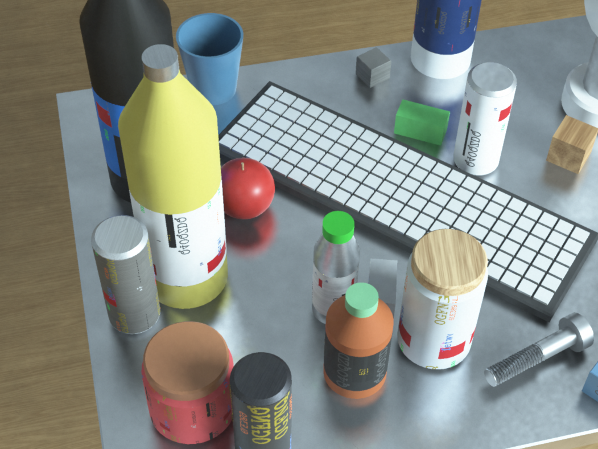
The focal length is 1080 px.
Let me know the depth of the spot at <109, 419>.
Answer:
104.8 cm
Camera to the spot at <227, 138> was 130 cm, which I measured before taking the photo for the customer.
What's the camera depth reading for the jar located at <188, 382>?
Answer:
99.9 cm
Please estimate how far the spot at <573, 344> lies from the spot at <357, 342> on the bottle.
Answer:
25.1 cm
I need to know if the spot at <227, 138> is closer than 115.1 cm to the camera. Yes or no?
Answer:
No
